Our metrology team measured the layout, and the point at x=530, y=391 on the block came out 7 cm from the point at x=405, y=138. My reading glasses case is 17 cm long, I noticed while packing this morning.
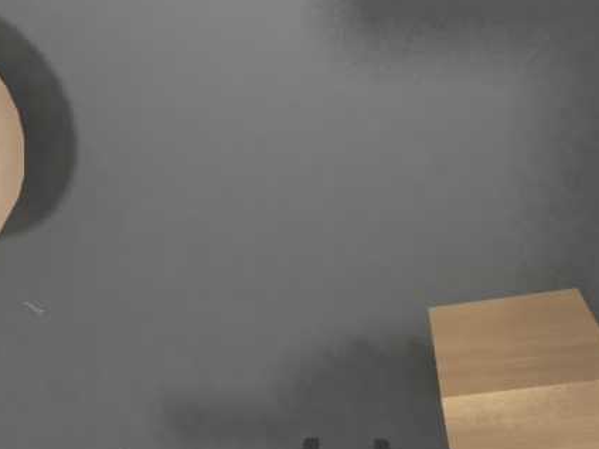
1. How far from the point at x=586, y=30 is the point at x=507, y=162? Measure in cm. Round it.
4
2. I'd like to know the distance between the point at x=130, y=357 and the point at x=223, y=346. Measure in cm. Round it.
3
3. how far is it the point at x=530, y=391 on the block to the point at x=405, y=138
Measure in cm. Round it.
7
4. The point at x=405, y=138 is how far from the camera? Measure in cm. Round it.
18
